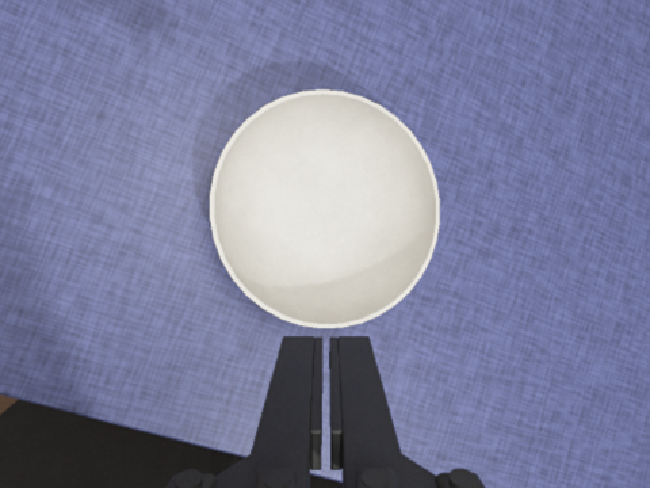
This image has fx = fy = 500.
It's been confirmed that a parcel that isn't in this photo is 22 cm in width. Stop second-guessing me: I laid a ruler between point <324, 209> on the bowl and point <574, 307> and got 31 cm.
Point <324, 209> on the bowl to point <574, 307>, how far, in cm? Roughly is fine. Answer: 31 cm
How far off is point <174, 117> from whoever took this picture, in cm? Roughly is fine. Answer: roughly 45 cm
